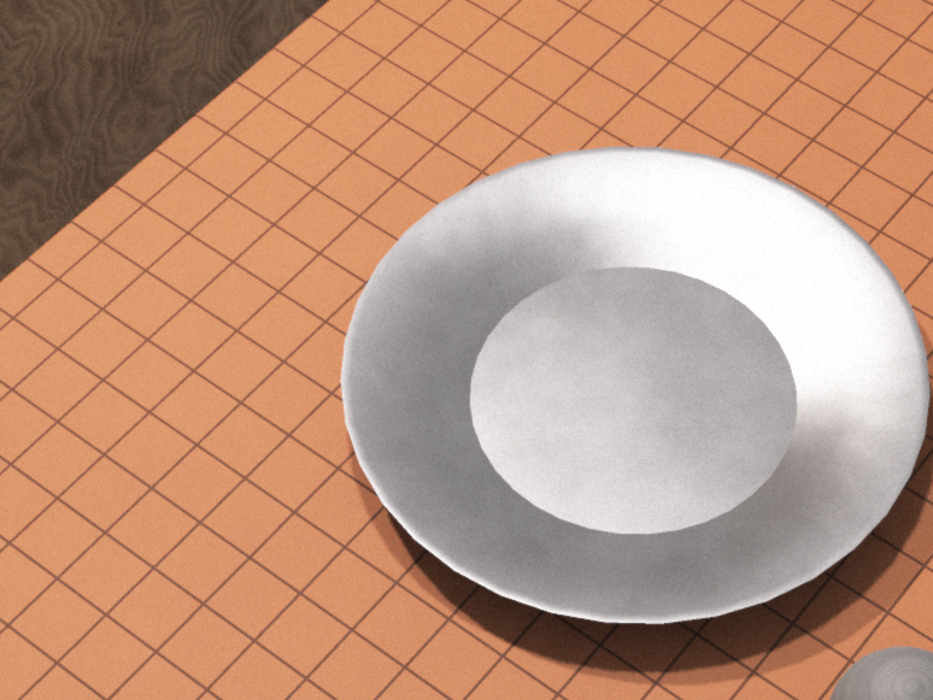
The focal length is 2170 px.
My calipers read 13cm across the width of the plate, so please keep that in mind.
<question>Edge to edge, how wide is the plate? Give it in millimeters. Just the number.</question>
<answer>130</answer>
